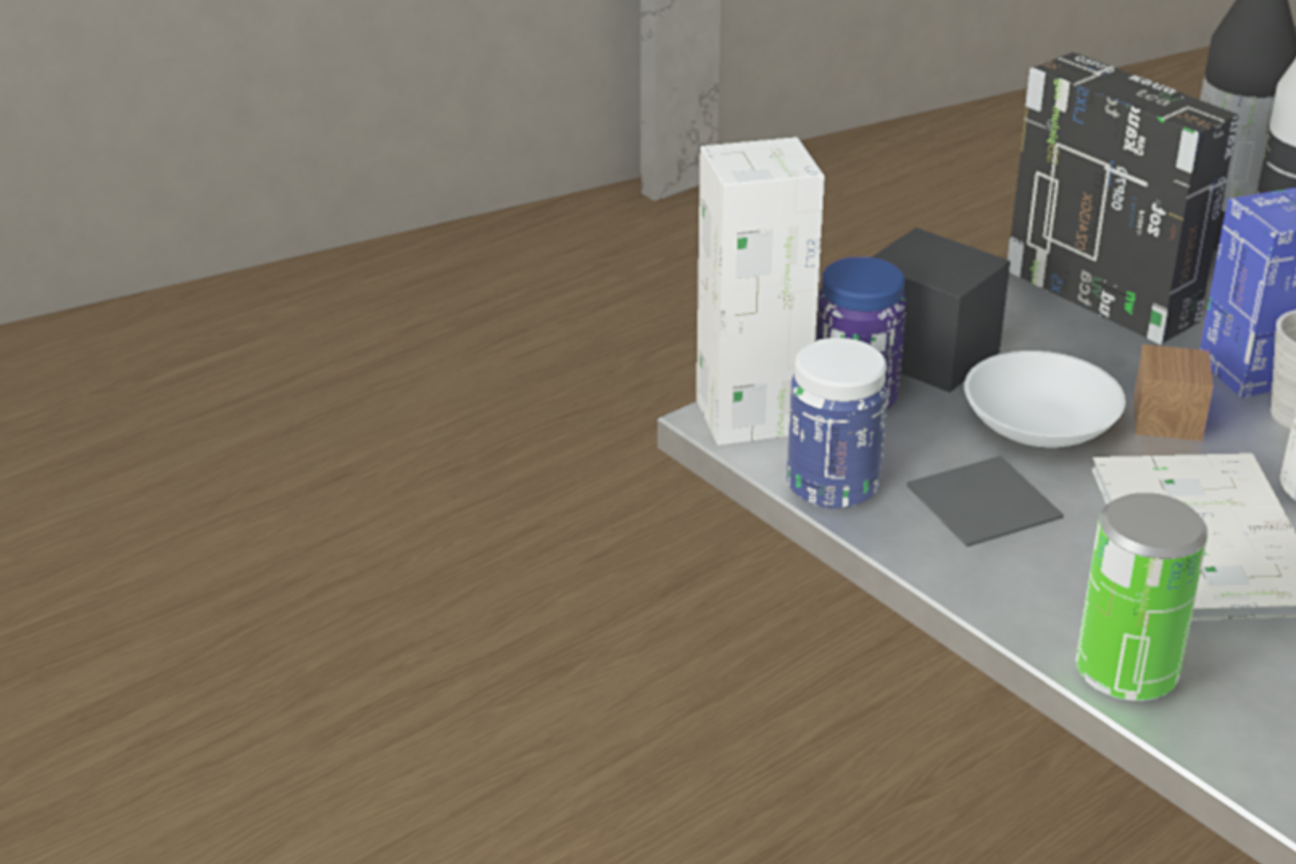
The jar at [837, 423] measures 0.07 m across.
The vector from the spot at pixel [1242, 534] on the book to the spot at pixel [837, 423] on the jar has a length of 0.3 m.
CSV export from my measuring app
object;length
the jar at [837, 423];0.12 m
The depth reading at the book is 1.32 m.
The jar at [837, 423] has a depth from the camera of 1.3 m.
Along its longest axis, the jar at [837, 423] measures 0.12 m.
